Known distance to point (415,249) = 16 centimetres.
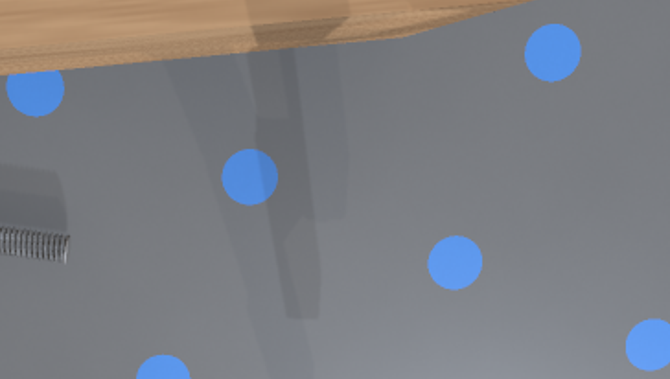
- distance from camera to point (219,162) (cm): 15
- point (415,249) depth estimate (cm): 16
